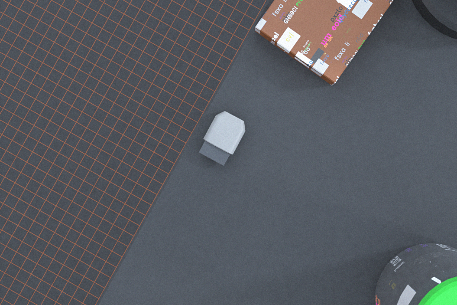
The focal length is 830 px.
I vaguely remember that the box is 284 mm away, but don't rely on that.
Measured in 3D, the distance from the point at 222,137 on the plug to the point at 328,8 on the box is 124 mm.
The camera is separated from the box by 611 mm.
